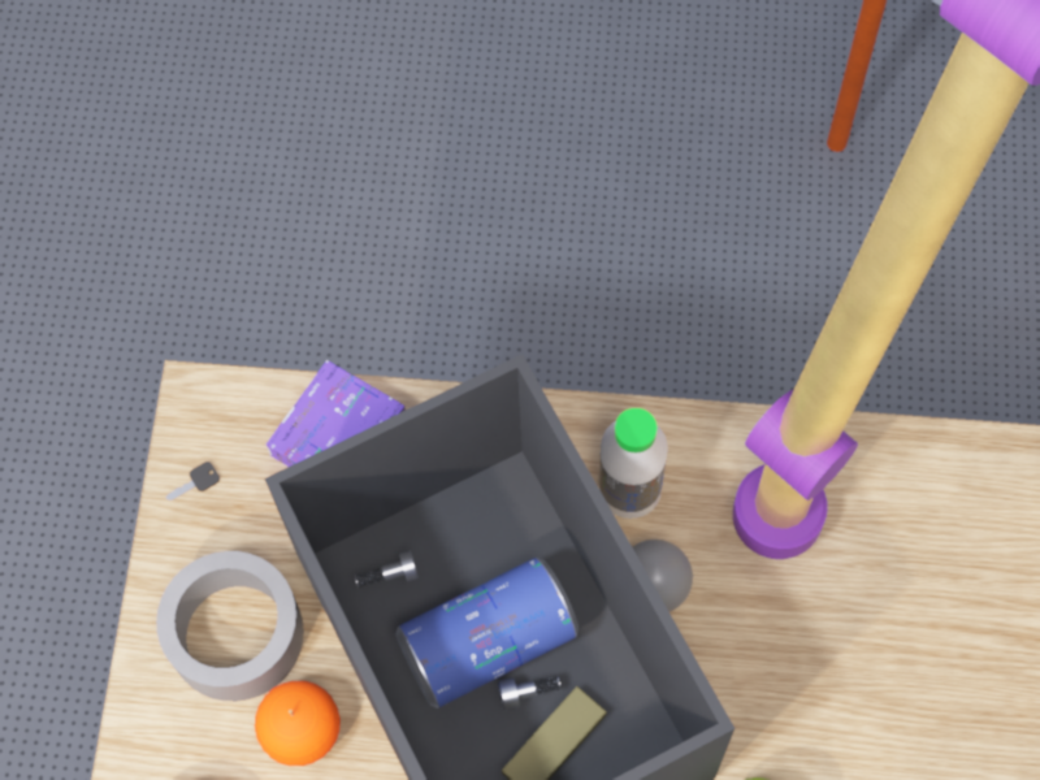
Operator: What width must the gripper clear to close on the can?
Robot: 0.2 ft
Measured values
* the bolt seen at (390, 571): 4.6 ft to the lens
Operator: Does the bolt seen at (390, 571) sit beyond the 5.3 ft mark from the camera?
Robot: No
